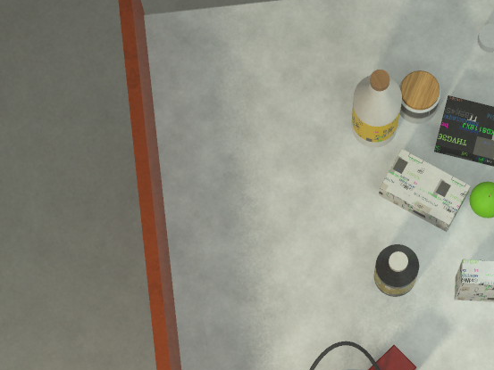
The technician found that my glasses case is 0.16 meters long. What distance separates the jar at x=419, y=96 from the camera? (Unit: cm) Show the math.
True size ≈ 6.0 cm
Edges: (402, 97), (439, 97)
Size in the image = 439 − 402 = 37 px
Focal length ≈ 2080 px
Depth = focal length × true size ÷ size in the image = 2080 × 6.0 ÷ 37 = 337.3 cm
